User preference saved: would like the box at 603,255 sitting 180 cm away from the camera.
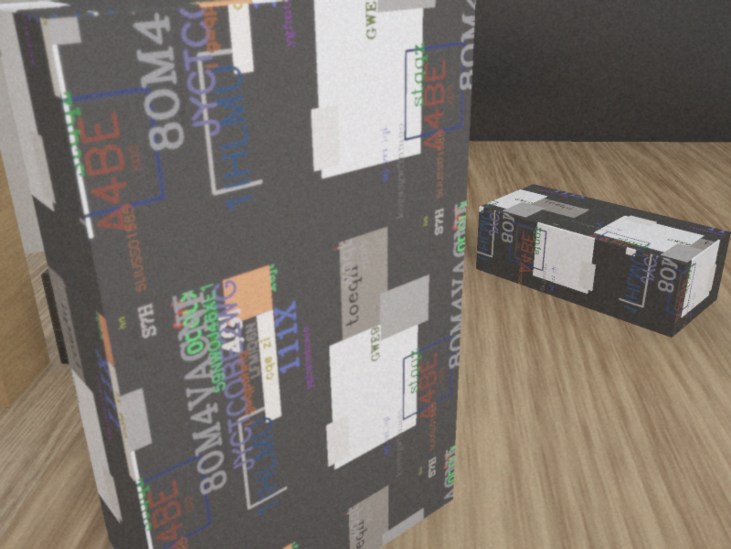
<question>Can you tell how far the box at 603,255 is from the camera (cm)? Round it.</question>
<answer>61 cm.</answer>
